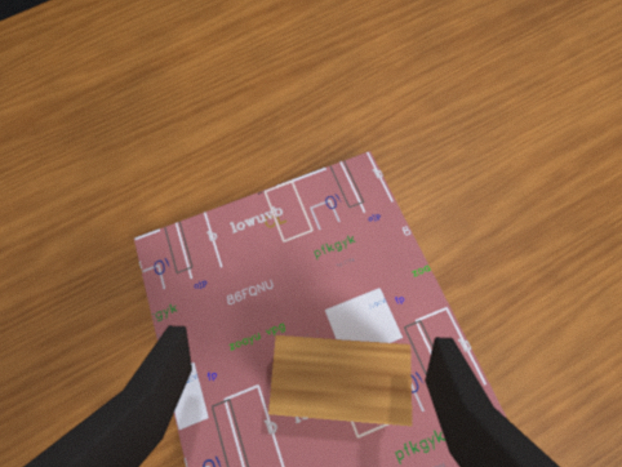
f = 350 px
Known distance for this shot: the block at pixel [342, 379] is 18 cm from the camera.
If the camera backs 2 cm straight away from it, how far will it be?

20 cm

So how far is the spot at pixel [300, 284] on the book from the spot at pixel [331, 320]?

3 cm

